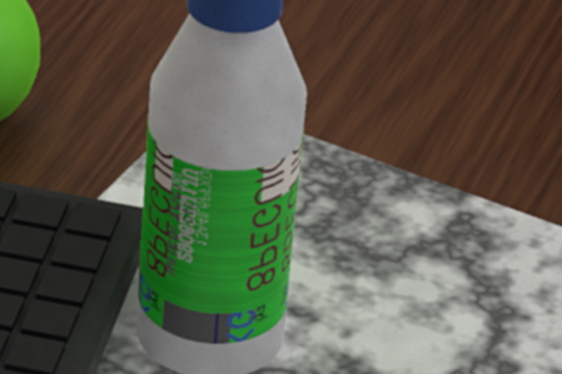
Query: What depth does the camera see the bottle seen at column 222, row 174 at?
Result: 35.5 in
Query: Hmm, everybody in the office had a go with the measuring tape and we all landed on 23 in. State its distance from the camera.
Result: 23 in
